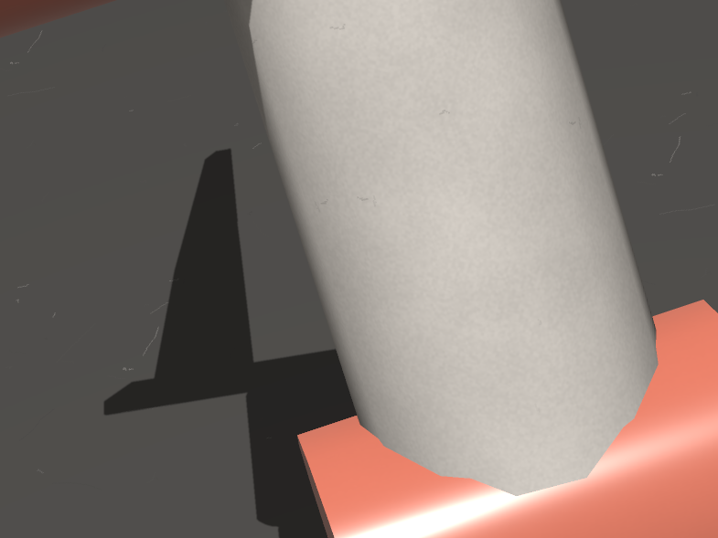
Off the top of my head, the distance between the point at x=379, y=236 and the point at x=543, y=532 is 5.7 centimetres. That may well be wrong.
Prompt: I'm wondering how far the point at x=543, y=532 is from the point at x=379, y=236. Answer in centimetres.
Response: roughly 5.6 centimetres

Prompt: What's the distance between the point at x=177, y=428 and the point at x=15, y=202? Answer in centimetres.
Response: roughly 13.4 centimetres

